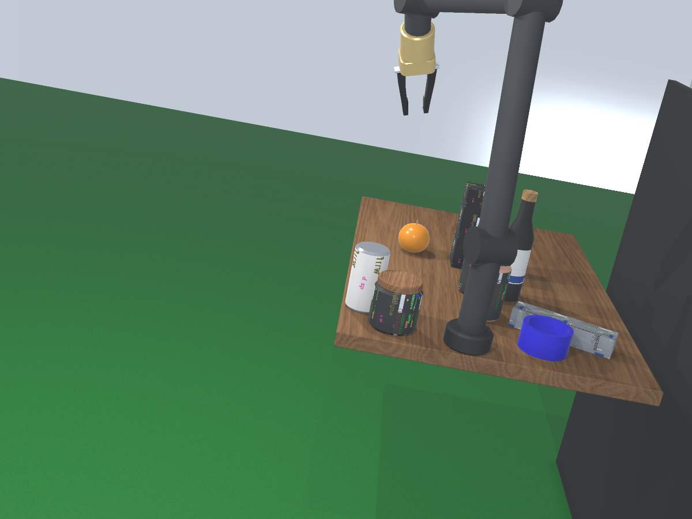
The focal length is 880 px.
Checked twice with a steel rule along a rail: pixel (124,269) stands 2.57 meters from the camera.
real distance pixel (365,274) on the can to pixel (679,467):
0.55 meters.
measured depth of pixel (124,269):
2.57 meters.
